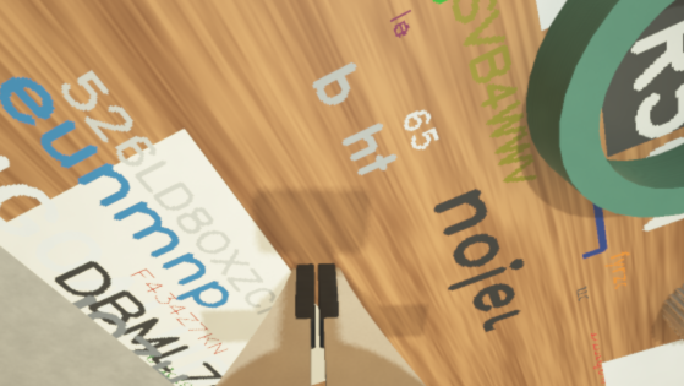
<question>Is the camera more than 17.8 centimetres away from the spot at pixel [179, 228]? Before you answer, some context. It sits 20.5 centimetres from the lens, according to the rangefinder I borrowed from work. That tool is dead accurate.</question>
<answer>Yes.</answer>
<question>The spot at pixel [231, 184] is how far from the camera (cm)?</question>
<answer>19.3 centimetres.</answer>
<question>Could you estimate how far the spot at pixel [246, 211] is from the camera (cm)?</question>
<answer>20.2 centimetres.</answer>
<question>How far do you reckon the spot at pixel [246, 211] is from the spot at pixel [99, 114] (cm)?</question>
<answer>8.1 centimetres.</answer>
